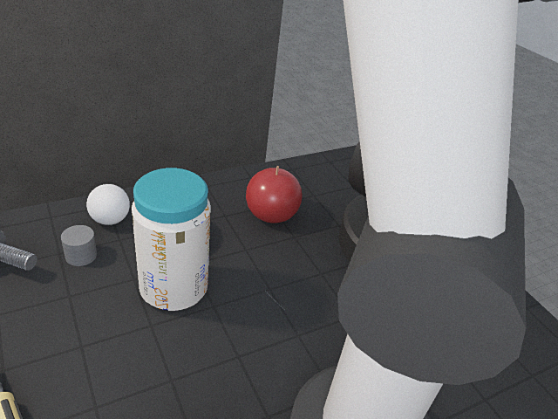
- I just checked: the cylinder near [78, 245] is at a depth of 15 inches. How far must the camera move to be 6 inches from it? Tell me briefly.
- That would be 9 inches.
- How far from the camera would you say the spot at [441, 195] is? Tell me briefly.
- The z-distance from the camera to the spot at [441, 195] is 6.3 inches.
